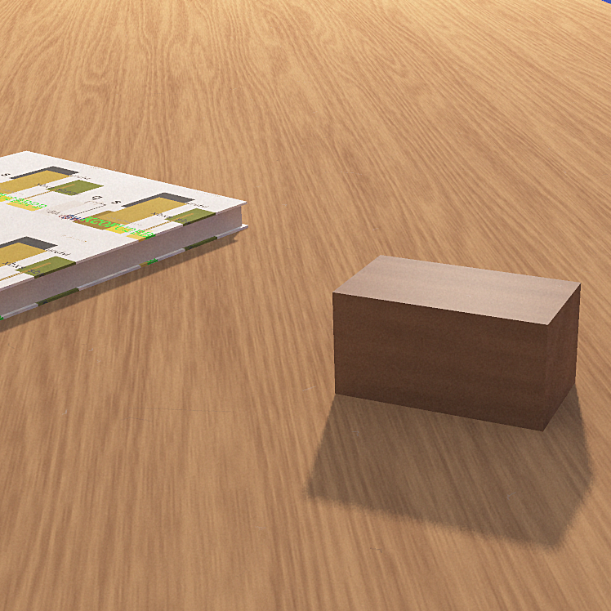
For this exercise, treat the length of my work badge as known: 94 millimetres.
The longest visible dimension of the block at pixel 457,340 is 72 millimetres.
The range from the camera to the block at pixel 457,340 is 343 millimetres.
